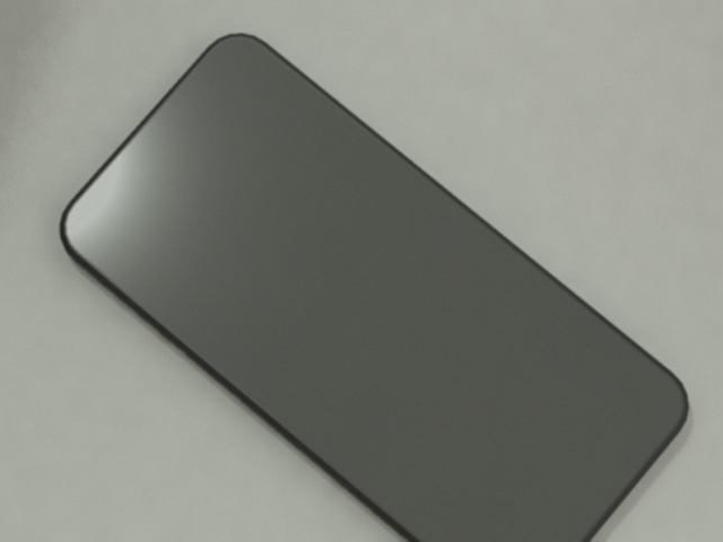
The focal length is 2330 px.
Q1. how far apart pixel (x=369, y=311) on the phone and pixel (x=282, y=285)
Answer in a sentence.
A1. Going straight from pixel (x=369, y=311) on the phone to pixel (x=282, y=285) covers 2.2 cm.

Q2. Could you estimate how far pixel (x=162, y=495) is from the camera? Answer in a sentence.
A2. The z-distance from the camera to pixel (x=162, y=495) is 55 cm.

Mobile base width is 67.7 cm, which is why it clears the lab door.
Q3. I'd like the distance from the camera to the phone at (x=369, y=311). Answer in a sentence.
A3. The range from the camera to the phone at (x=369, y=311) is 55.1 cm.

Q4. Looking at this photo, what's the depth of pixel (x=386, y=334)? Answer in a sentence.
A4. Seen from the camera, pixel (x=386, y=334) lies at a depth of 55 cm.

